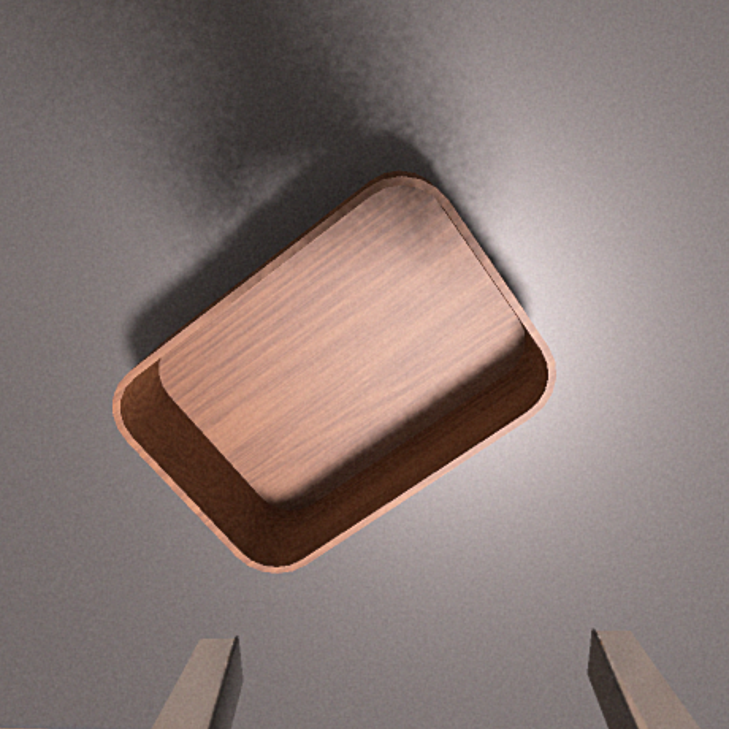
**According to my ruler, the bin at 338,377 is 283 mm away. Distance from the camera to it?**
283 mm

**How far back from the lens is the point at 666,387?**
Approximately 282 mm

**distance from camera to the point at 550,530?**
Approximately 304 mm

